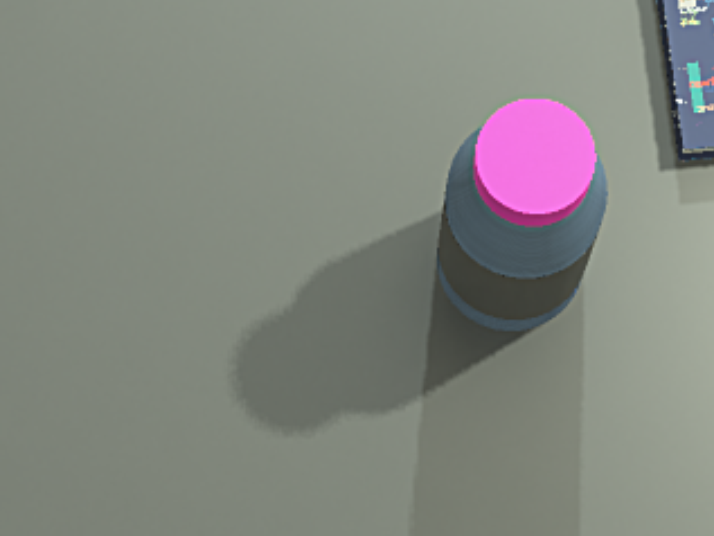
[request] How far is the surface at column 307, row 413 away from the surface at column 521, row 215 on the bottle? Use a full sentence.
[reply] In the real scene, the surface at column 521, row 215 on the bottle and the surface at column 307, row 413 are separated by 4.9 inches, point to point.
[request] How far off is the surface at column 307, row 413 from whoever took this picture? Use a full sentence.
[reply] Along the camera's viewing axis, the surface at column 307, row 413 is 34.7 inches out.
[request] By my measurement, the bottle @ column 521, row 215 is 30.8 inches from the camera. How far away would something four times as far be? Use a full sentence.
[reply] That would be 123.2 inches.
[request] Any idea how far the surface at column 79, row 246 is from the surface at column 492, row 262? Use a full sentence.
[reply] The surface at column 79, row 246 and the surface at column 492, row 262 are 5.4 inches apart.
